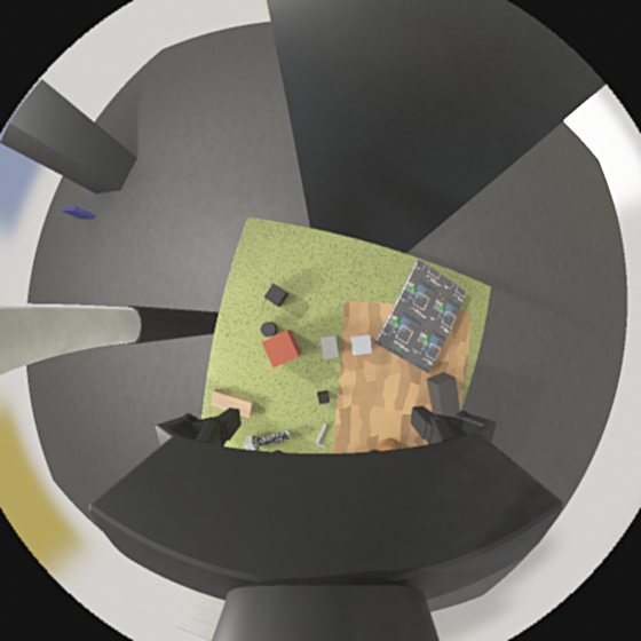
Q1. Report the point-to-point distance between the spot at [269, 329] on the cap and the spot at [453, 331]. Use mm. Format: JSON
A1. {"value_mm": 350}

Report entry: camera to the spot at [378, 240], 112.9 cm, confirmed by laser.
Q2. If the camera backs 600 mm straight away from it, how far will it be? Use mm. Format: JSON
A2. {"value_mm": 1729}

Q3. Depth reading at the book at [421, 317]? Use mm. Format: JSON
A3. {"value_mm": 391}

